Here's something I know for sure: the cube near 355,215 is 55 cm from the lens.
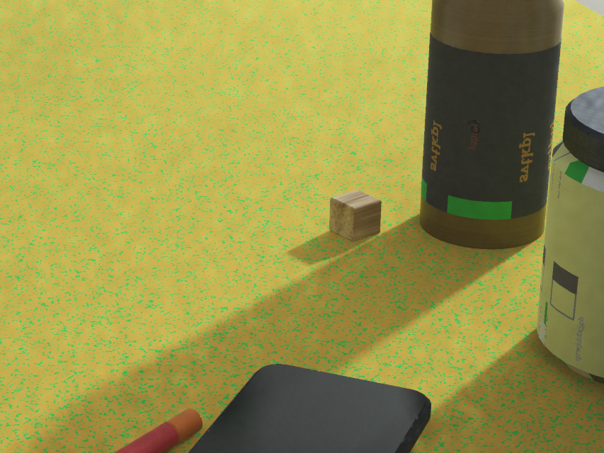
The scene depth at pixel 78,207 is 57 cm.
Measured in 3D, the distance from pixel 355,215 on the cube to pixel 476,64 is 6 cm.
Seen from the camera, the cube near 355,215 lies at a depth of 55 cm.
